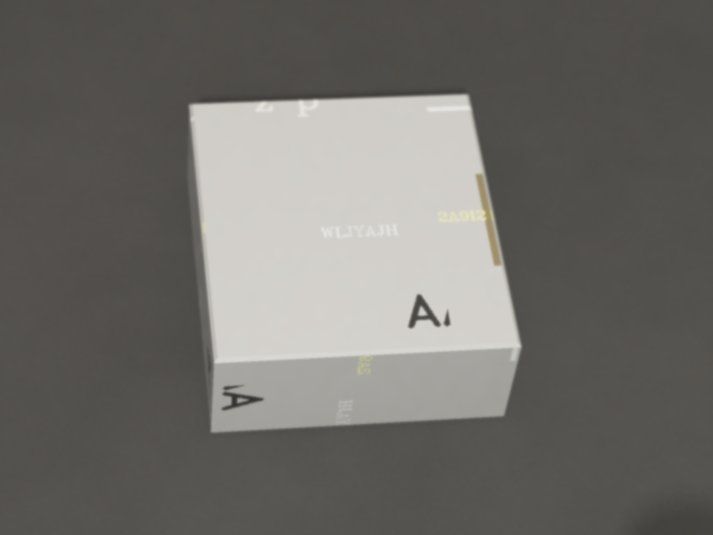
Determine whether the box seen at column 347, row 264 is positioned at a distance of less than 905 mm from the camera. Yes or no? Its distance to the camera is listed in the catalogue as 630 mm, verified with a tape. yes
